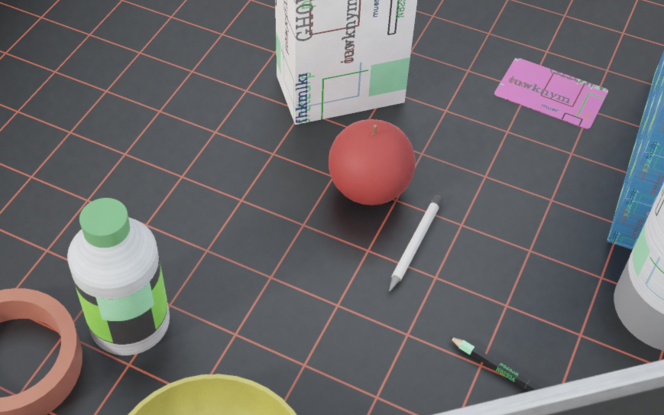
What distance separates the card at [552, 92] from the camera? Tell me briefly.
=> Close to 85.2 centimeters.
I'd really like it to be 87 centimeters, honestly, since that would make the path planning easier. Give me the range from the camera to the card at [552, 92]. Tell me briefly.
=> I'd estimate 85.2 centimeters.
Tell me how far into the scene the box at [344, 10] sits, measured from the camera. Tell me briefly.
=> It's roughly 73.7 centimeters from the lens.
